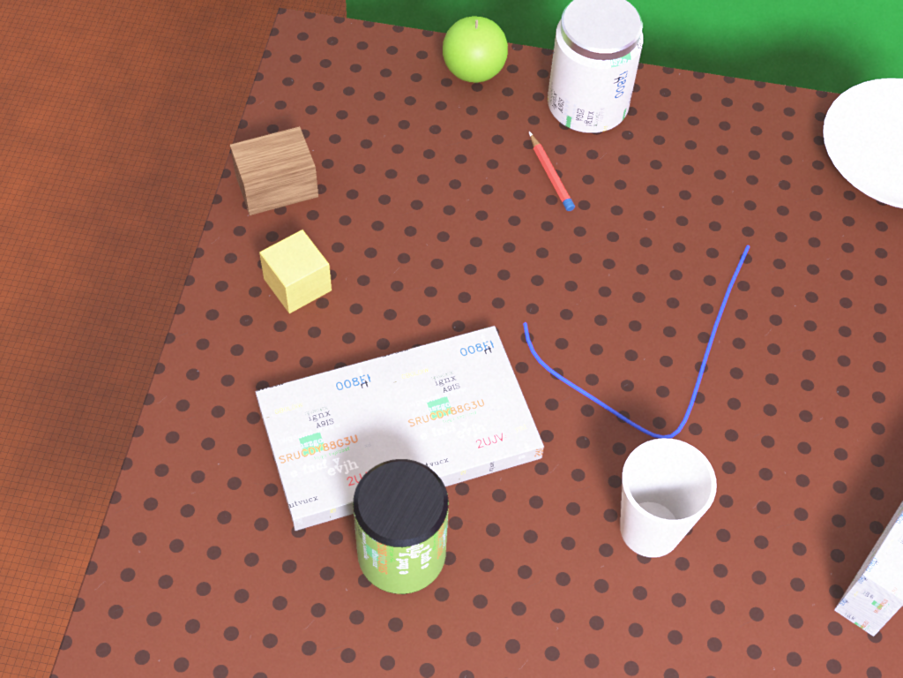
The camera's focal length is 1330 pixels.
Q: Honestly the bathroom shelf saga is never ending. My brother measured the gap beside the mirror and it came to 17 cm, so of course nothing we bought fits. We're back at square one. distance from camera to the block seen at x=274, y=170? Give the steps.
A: Actual size ≈ 7.4 cm
Endpoints: (238, 180), (312, 160)
Size in pixels = √((312 − 238)² + (180 − 160)²) = 77 px
Distance from the camera = focal length × actual size / size in pixels = 1330 × 7.4 / 77 = 127.8 cm
